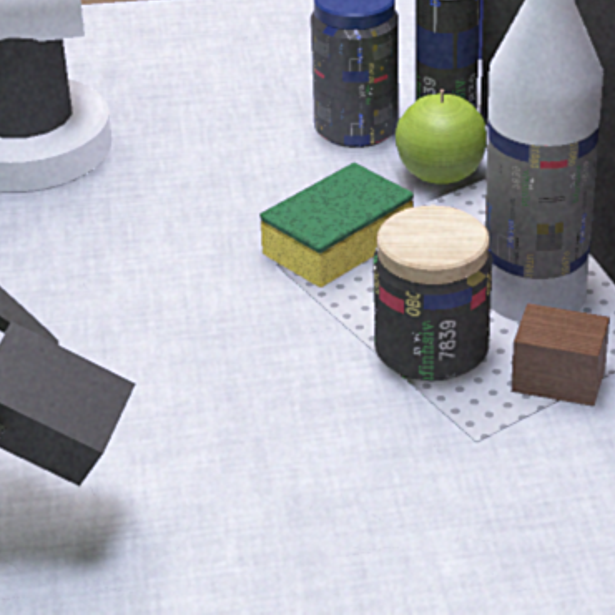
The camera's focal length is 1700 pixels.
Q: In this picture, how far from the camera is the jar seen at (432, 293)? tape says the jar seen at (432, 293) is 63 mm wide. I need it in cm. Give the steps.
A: True size = 6.3 cm (from the question)
Edge pixels: (374, 293), (491, 293)
Size in the image = 491 - 374 = 117 px
Distance = focal length * true size / size in the image = 1700 * 6.3 / 117 = 91.5 cm
